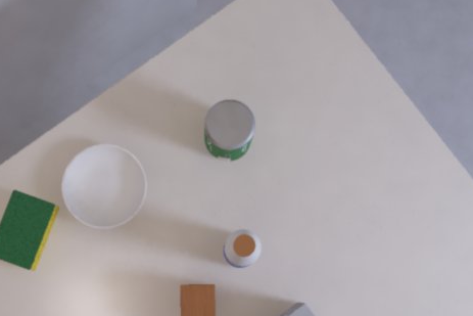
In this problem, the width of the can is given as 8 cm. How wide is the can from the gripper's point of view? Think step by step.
True span = 8.0 cm (your figure)
No estimate is needed, so the answer is 8.0 cm.
